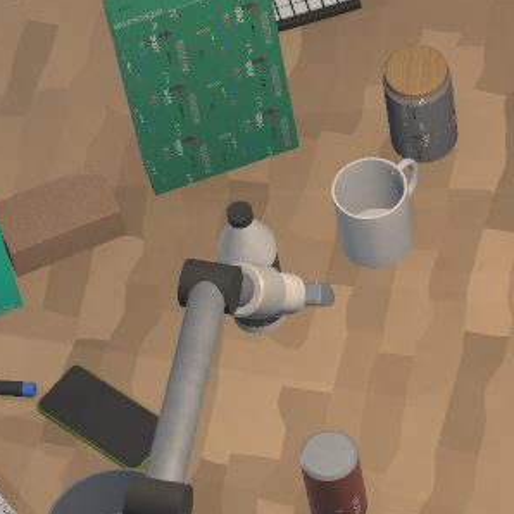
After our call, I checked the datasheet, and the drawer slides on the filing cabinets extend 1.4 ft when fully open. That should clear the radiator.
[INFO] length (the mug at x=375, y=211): 0.4 ft.
